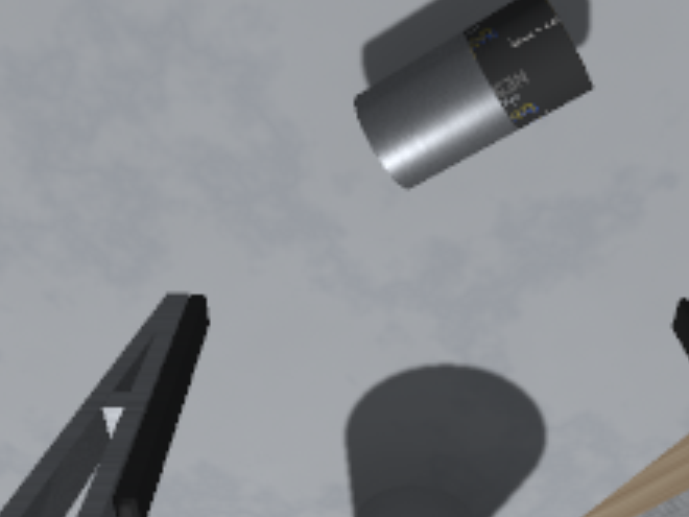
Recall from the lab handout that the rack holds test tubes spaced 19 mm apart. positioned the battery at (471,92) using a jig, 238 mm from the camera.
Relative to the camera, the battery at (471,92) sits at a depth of 238 mm.
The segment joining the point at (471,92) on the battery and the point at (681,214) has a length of 133 mm.
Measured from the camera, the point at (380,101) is 252 mm away.
